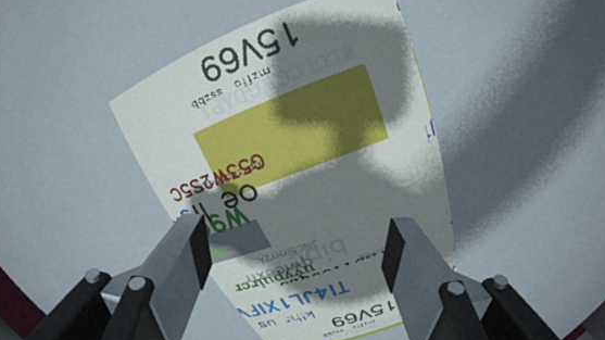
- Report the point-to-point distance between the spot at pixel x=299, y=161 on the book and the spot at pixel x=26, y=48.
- 19.2 cm
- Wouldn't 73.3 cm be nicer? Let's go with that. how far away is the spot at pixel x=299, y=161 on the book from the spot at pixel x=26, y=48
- 19.2 cm
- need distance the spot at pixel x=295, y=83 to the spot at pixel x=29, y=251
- 27.9 cm
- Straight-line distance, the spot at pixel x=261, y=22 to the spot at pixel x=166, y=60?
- 5.2 cm
